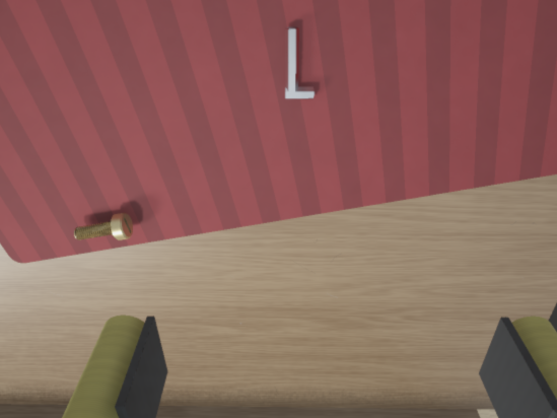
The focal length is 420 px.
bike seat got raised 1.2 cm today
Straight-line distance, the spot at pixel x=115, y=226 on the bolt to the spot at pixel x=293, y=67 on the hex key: 19.6 cm.
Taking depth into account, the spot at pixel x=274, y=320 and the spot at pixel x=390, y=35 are 29.1 cm apart.
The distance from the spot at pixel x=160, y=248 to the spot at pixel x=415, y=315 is 26.4 cm.
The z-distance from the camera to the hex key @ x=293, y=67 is 29.5 cm.
